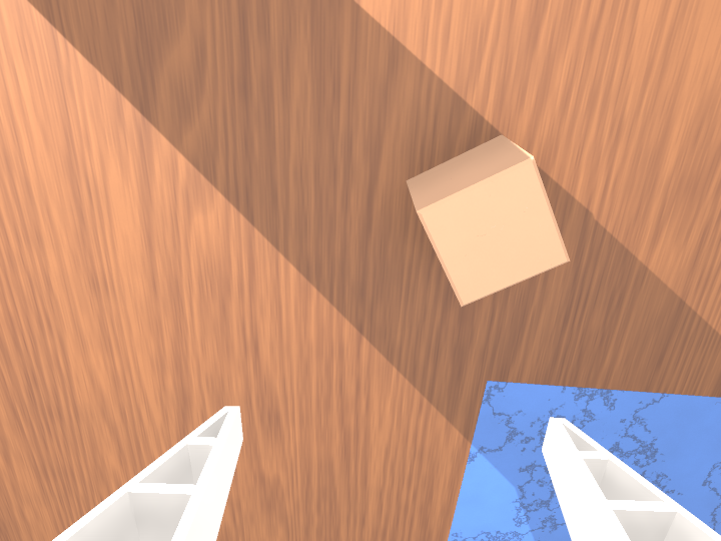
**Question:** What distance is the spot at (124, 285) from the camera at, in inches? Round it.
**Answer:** 11

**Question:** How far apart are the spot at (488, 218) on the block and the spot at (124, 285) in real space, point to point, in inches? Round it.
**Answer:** 8

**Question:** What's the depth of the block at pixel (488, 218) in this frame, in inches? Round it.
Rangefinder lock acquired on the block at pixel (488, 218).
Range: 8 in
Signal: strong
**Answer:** 8

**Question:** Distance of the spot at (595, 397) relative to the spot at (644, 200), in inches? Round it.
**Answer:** 5

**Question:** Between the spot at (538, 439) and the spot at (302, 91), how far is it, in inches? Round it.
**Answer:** 10

